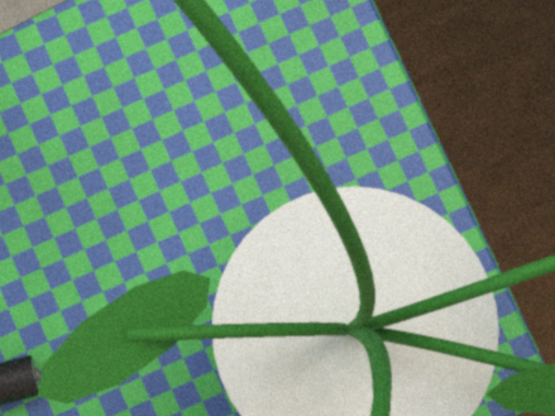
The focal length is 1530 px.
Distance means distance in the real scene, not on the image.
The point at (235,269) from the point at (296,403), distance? 44 mm
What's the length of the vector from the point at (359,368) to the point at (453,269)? 41 mm
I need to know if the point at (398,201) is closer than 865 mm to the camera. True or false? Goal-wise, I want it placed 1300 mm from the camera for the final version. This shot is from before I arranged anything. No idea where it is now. true
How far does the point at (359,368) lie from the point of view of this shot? 465 mm
